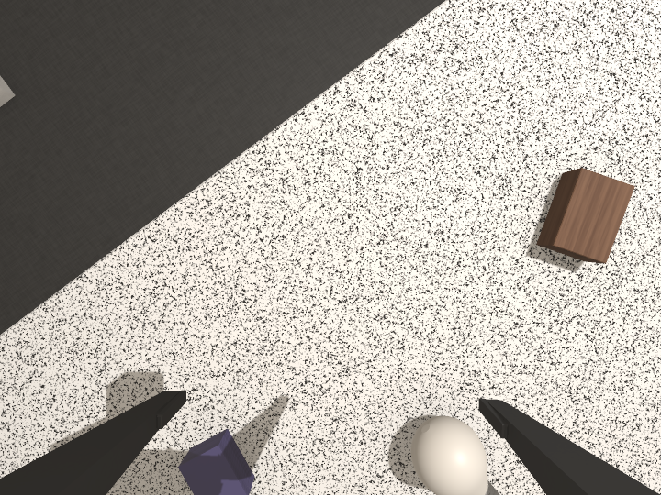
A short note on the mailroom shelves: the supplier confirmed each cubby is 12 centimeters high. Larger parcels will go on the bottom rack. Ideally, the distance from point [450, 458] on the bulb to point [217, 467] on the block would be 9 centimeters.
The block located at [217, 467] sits 29 centimeters from the camera.
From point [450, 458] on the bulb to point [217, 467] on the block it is 19 centimeters.
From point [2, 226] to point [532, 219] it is 158 centimeters.
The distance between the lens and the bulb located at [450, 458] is 26 centimeters.
